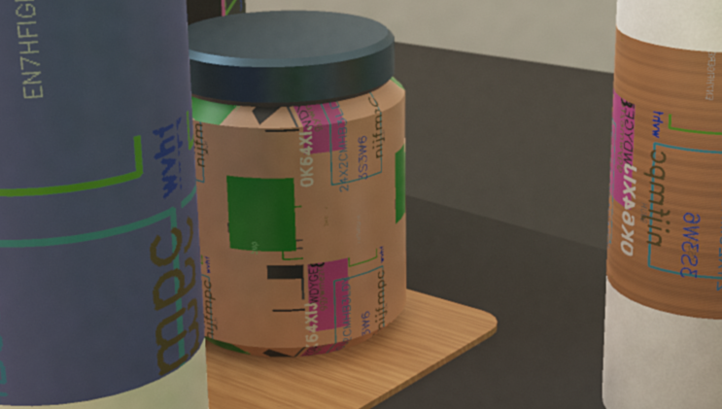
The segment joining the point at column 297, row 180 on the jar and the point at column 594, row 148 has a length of 102.1 in.
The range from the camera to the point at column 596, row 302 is 20.8 in.
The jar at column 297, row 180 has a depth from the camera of 18.1 in.
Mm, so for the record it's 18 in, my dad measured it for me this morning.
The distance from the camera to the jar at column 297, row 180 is 18 in.
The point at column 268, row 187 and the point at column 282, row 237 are 0.6 in apart.
